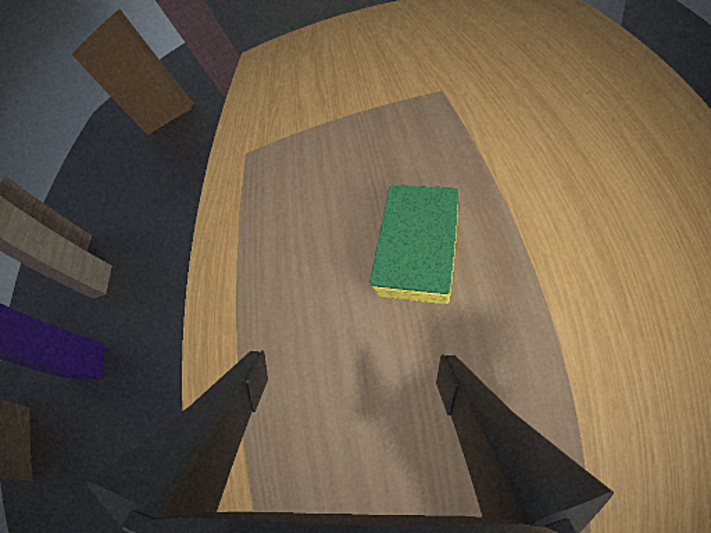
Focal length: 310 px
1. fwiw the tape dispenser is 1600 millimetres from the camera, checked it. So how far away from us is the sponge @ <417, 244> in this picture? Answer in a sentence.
The z-distance from the camera to the sponge @ <417, 244> is 263 millimetres.
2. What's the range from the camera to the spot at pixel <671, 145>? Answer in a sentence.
The spot at pixel <671, 145> has a depth from the camera of 252 millimetres.
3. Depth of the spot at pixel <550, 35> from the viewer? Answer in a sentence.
The camera is separated from the spot at pixel <550, 35> by 395 millimetres.
